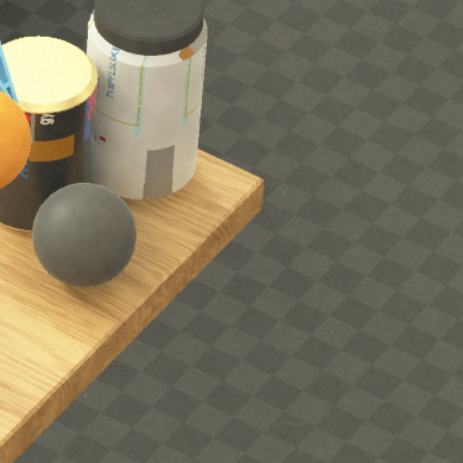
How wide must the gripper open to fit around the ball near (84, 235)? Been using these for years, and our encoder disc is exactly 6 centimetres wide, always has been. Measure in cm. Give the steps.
Distance: about 296.5 cm
Endpoints: (32, 235), (135, 235)
Span in the image = 135 - 32 = 103 px
Focal length: about 4680 px
Real span = distance * span in the image / focal length = 296.5 * 103 / 4680 = 6.5 cm
